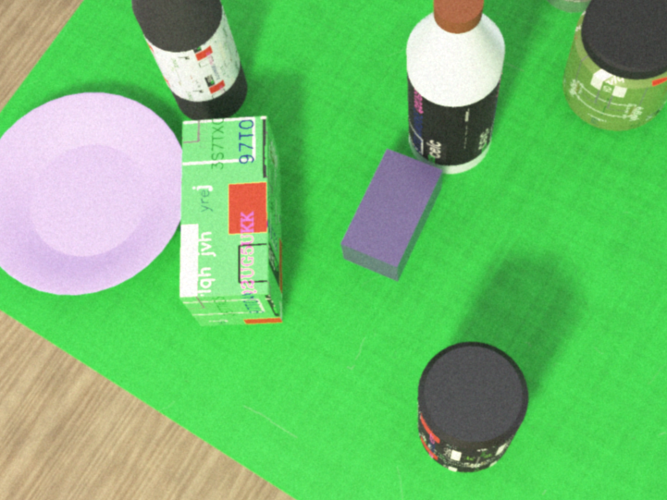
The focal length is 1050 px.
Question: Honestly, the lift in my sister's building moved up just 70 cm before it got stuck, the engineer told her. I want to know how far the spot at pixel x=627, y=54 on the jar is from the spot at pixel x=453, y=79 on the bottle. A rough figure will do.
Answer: approx. 14 cm

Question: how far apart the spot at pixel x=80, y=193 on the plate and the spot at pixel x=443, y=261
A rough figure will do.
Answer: approx. 29 cm

